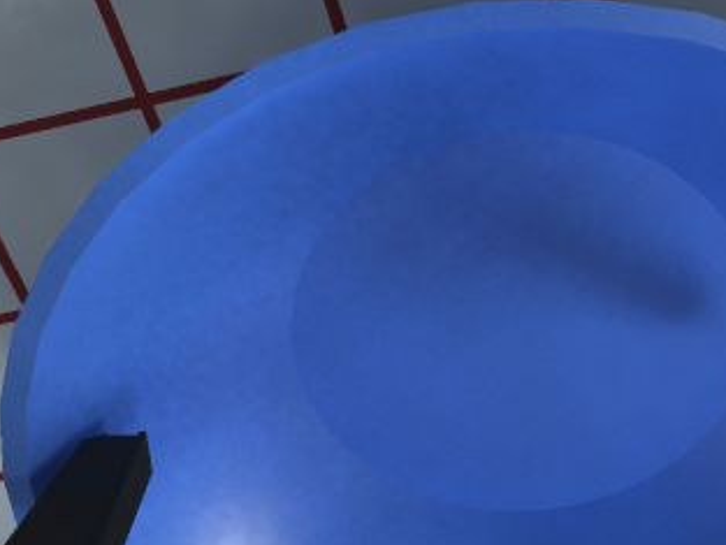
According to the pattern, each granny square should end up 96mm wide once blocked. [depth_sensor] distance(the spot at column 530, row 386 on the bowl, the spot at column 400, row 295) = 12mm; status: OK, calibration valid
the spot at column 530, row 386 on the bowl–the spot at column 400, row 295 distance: 12mm
